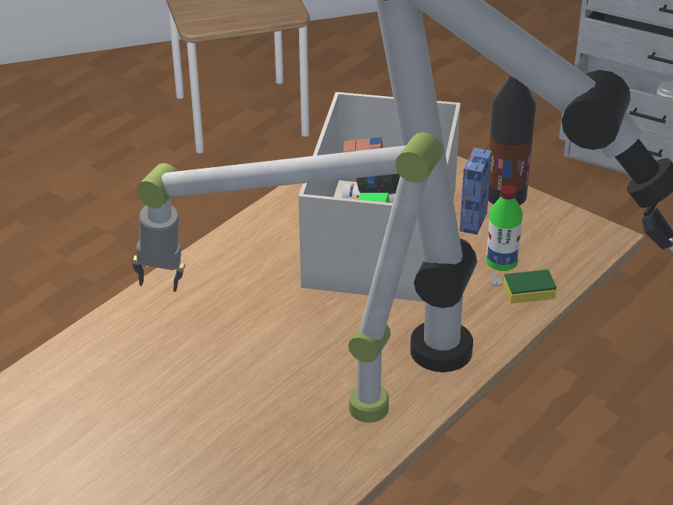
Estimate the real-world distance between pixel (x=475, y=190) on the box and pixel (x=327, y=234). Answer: 0.35 metres
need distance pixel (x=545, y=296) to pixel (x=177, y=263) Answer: 0.72 metres
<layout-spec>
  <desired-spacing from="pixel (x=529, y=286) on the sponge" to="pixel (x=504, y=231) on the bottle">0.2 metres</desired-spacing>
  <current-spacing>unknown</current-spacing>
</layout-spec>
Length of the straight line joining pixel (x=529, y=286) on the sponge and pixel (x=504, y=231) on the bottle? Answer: 0.12 metres
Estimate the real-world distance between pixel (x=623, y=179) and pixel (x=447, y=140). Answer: 1.84 metres
